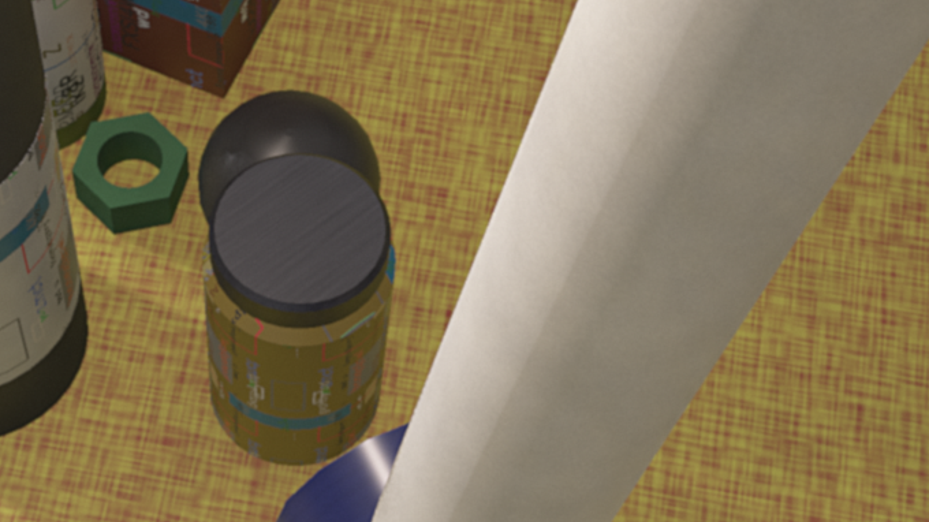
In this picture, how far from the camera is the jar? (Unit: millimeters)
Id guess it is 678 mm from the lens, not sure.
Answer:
about 586 mm
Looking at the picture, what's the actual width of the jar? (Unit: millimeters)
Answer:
about 58 mm
